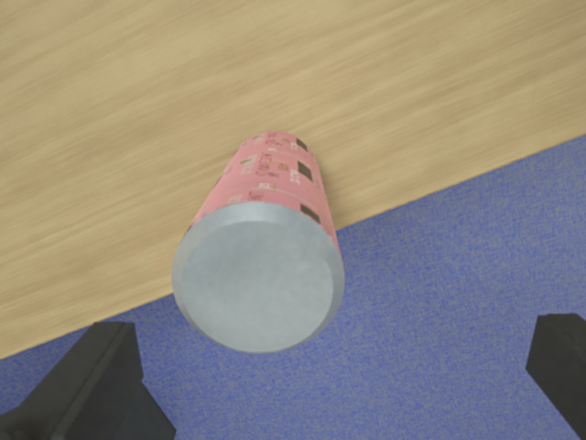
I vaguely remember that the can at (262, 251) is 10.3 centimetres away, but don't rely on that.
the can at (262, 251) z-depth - 11.4 centimetres
